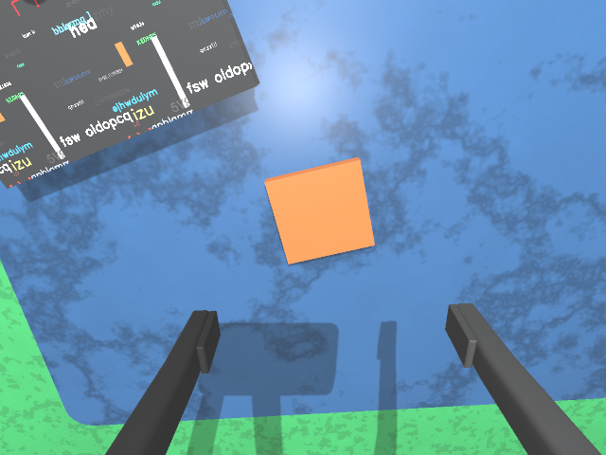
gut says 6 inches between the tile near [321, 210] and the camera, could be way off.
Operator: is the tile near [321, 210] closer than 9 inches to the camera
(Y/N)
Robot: Y
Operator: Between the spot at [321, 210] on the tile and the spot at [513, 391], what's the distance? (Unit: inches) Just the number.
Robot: 5
